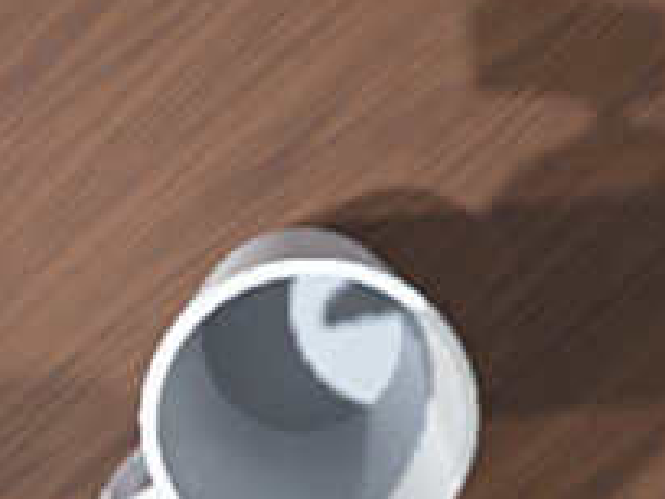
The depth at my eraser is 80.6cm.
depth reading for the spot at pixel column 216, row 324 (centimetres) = 27.4
